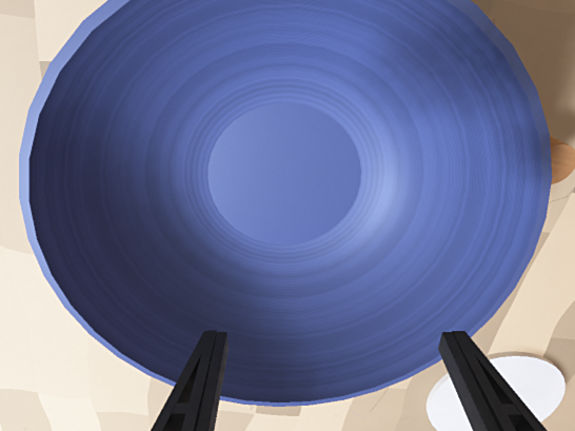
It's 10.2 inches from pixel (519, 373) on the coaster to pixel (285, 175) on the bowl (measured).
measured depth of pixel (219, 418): 13.5 inches
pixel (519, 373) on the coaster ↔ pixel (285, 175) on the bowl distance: 10.2 inches
